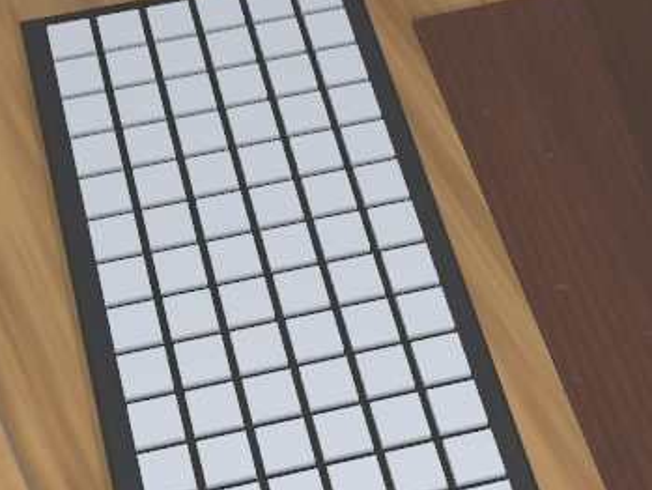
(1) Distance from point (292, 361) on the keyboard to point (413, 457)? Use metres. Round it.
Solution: 0.05 m.
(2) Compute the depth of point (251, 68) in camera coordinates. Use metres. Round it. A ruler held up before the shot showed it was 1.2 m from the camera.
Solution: 1.2 m.
